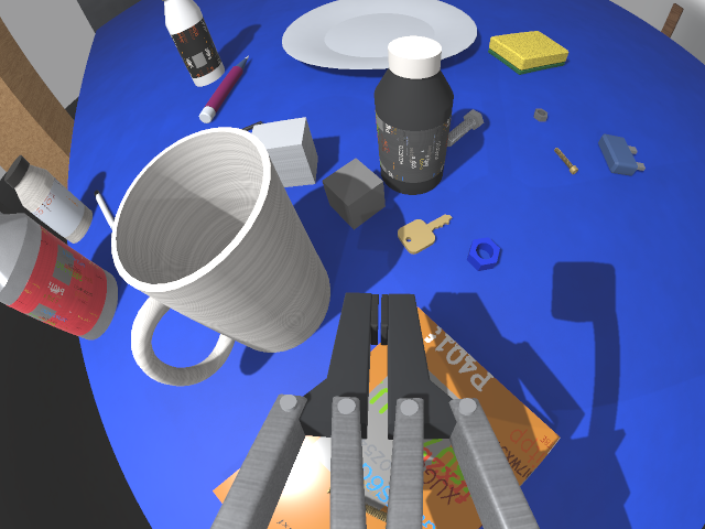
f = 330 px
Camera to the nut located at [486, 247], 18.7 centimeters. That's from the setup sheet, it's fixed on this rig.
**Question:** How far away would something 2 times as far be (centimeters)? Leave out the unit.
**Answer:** 37.4

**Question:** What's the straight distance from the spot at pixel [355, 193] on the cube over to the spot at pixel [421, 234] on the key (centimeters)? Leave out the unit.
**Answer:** 4.8

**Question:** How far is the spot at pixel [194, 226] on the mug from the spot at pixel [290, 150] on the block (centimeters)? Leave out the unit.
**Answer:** 7.8

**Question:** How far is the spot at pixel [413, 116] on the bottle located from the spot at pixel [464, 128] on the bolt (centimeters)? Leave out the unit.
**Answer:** 9.1

